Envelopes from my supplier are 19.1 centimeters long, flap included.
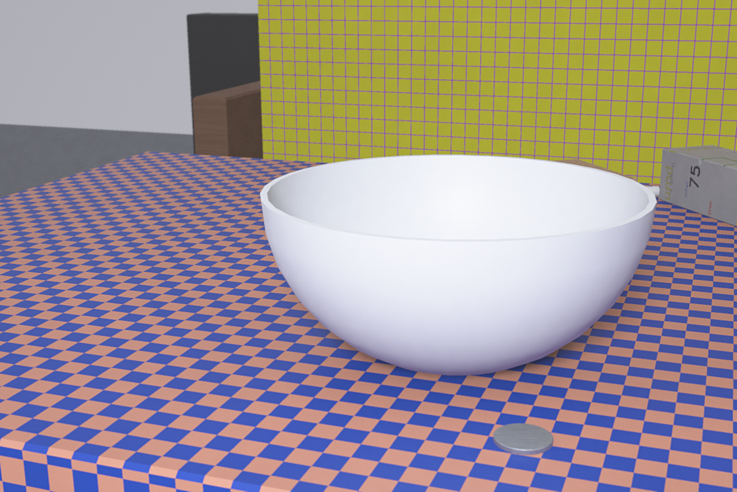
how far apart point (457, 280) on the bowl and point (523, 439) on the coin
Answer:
6.2 centimeters.
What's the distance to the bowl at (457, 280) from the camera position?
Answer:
35.9 centimeters.
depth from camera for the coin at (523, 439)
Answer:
35.8 centimeters.
